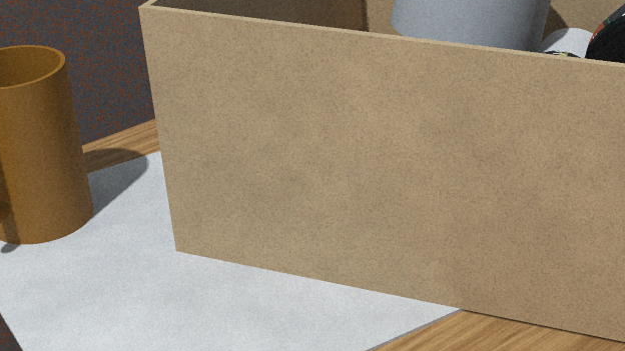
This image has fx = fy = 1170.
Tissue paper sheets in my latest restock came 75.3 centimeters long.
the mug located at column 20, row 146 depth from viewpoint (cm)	76.1
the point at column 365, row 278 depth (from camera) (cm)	71.5
